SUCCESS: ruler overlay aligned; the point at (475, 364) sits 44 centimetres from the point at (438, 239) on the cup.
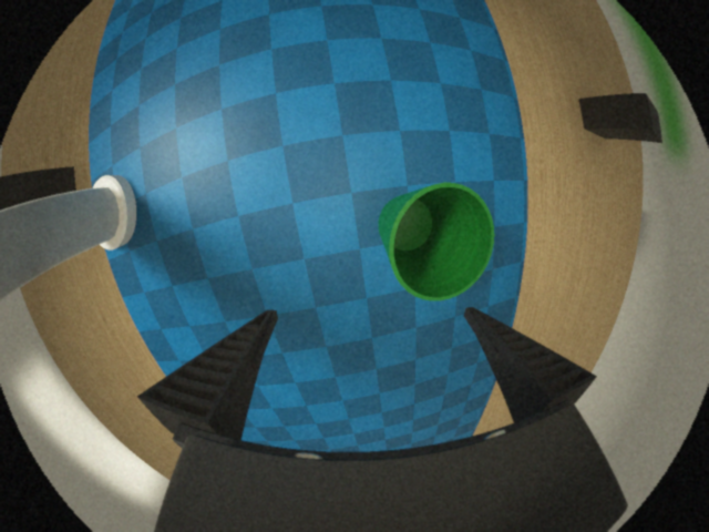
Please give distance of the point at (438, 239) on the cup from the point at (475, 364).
44 centimetres
